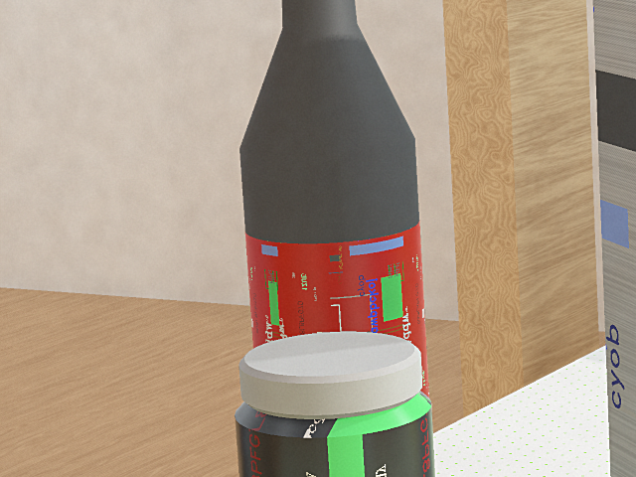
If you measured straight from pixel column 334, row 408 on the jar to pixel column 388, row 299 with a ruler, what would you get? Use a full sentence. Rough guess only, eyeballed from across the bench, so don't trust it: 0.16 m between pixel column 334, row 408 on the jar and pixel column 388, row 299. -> The vector from pixel column 334, row 408 on the jar to pixel column 388, row 299 has a length of 0.201 m.
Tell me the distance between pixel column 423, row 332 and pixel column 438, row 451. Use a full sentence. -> The 3D distance between pixel column 423, row 332 and pixel column 438, row 451 comes to 0.182 m.
